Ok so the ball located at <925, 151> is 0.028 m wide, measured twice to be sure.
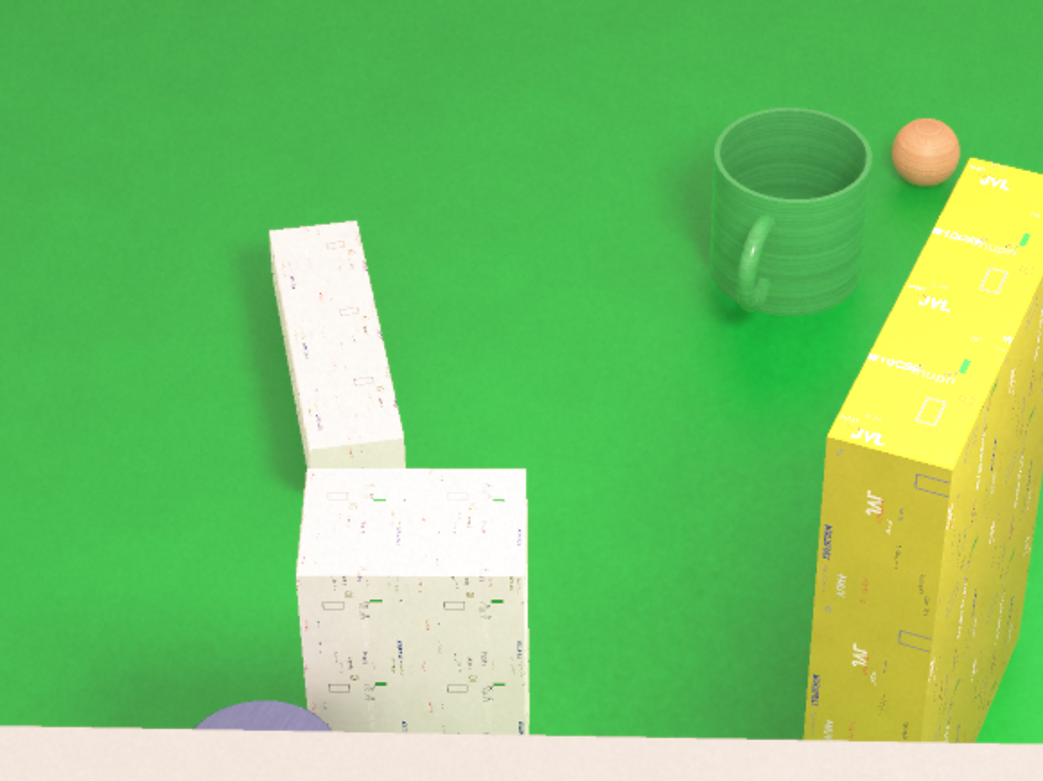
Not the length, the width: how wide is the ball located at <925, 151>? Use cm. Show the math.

Actual size = 2.8 cm (given)
Answer: 2.8 cm
